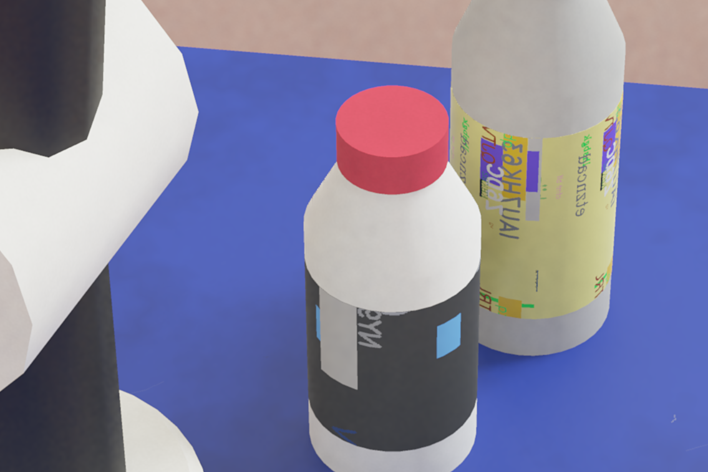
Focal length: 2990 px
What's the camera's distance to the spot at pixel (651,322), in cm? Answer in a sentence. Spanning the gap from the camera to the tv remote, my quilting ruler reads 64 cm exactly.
The spot at pixel (651,322) sits about 90.2 cm away.
